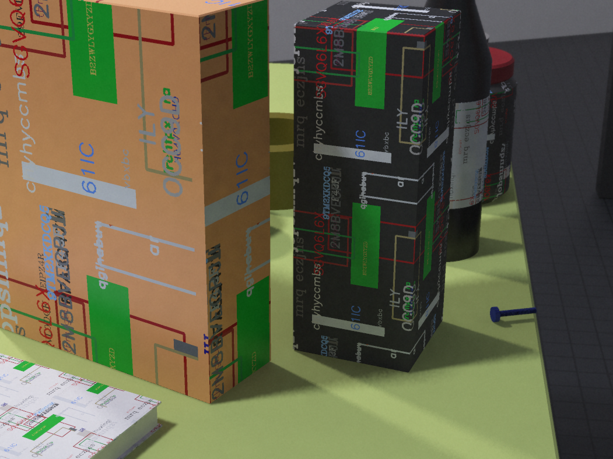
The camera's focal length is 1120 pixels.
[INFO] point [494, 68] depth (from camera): 845 mm
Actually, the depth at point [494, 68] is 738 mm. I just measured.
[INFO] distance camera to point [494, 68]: 738 mm
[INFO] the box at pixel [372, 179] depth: 526 mm
